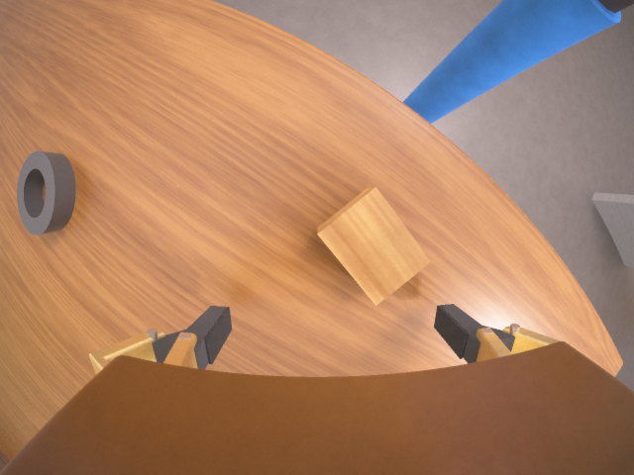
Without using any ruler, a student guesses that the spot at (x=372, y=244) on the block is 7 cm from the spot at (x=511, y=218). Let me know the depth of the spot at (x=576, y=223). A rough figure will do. The distance between the lens and the spot at (x=576, y=223) is 95 cm.
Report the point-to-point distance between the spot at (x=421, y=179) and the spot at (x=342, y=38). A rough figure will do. Straight-line distance, the spot at (x=421, y=179) to the spot at (x=342, y=38): 102 cm.
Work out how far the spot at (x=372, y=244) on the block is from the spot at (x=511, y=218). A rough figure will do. Going straight from the spot at (x=372, y=244) on the block to the spot at (x=511, y=218) covers 9 cm.
